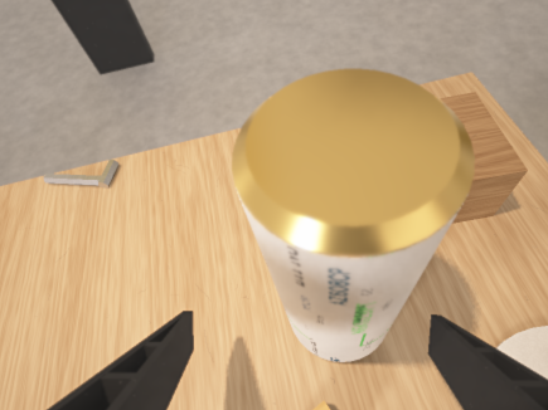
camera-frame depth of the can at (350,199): 6.6 cm
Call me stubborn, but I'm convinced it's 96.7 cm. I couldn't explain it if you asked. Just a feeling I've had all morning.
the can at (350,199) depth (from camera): 6.6 cm
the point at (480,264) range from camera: 18.8 cm
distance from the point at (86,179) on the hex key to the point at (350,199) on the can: 24.2 cm
